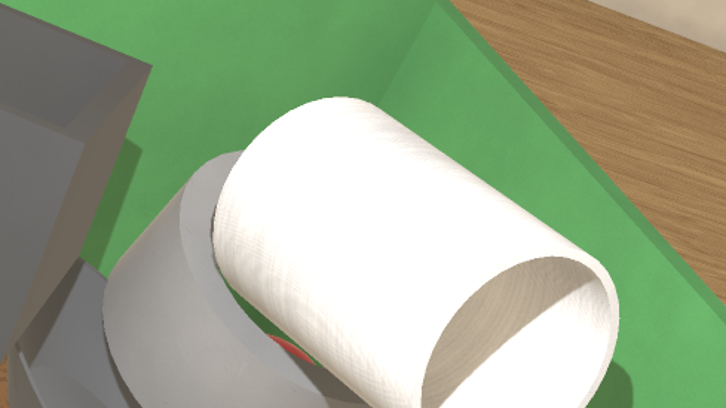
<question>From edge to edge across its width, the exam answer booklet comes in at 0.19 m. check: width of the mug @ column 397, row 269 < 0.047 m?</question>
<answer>No</answer>
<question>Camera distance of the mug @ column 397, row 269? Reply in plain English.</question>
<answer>Somewhere near 0.709 m.</answer>
